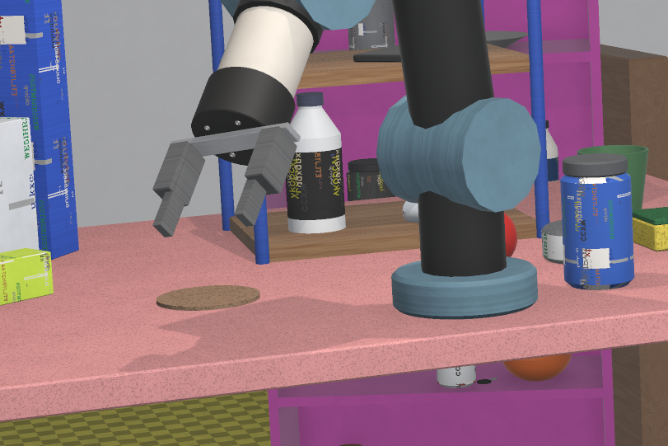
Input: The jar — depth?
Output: Around 2.08 m.
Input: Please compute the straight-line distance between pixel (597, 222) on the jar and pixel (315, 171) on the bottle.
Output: Around 0.42 m.
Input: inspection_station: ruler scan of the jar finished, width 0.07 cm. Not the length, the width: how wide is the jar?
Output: It looks closer to 0.07 m, so I'd double-check that 0.07 cm.
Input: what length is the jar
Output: Around 0.13 m.
